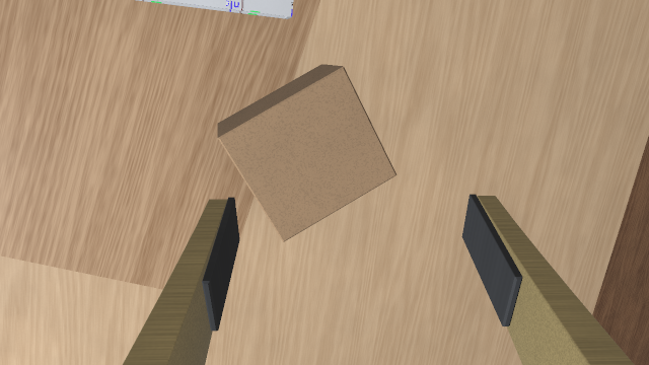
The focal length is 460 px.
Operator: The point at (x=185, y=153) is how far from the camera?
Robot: 28 centimeters
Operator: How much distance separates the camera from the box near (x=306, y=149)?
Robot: 24 centimeters
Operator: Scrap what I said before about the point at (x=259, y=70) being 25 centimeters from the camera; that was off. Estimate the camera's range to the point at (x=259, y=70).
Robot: 27 centimeters
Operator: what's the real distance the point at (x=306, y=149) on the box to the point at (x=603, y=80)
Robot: 23 centimeters
